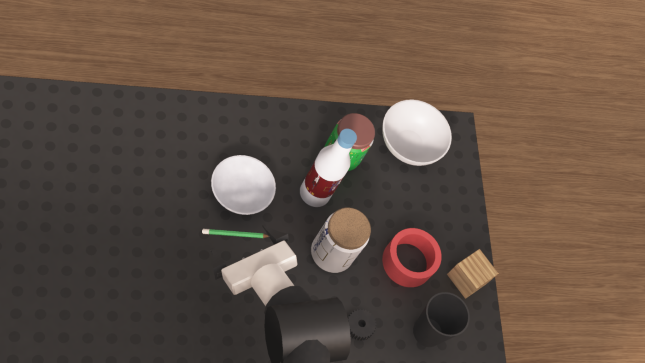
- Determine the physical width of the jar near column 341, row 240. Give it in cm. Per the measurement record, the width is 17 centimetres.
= 17
